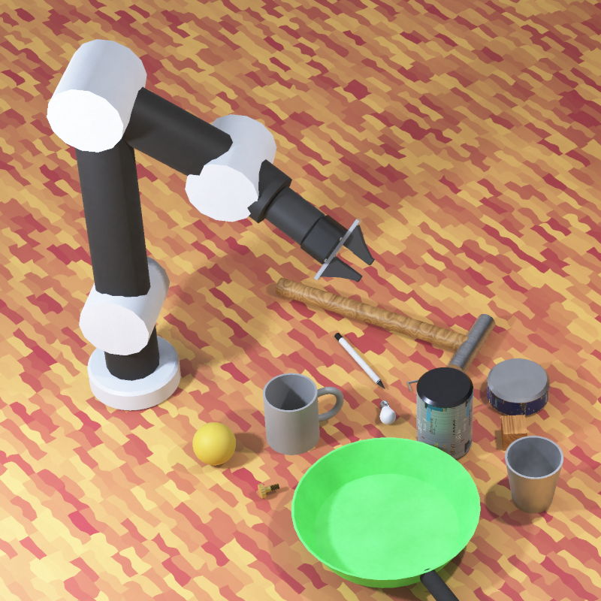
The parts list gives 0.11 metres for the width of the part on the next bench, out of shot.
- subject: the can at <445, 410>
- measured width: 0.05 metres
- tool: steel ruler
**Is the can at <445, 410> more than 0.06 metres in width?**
No

